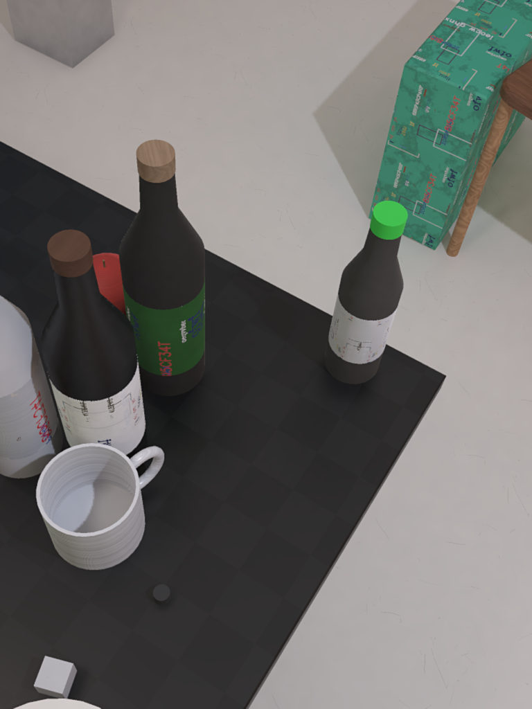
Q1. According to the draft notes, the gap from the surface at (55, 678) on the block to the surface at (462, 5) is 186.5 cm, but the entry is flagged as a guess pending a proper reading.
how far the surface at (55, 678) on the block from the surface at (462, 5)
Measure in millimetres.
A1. ~1527mm

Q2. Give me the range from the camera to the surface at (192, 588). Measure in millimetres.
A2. ~762mm

